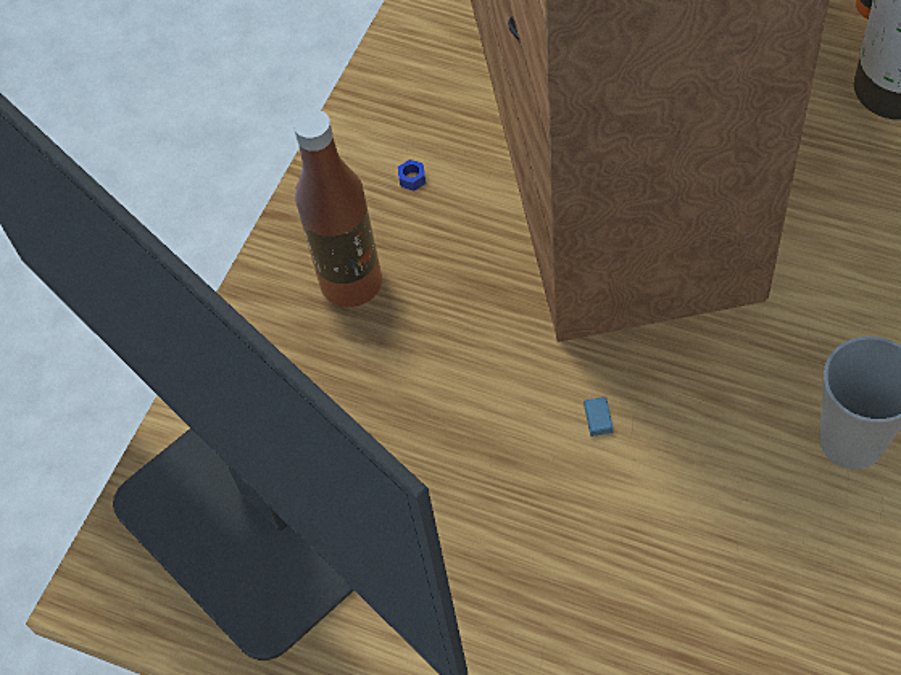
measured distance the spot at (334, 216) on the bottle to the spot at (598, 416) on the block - 0.29 m
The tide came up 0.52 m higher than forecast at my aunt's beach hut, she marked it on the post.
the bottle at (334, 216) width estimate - 0.057 m
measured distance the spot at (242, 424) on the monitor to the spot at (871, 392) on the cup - 0.564 m
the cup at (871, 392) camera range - 1.253 m
